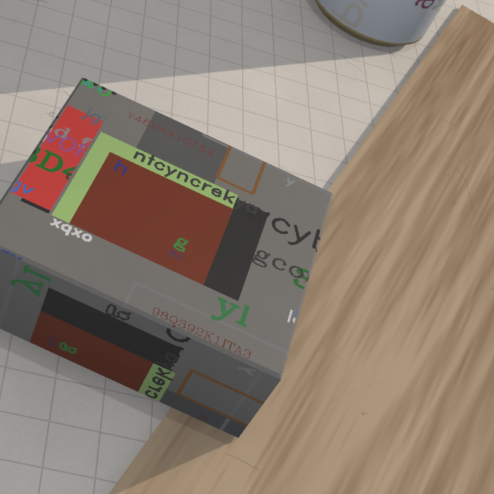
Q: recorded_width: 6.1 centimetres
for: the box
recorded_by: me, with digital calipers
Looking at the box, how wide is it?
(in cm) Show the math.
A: Real span ≈ 6.1 cm, as given
There's nothing to calculate: the width is 6.1 cm.
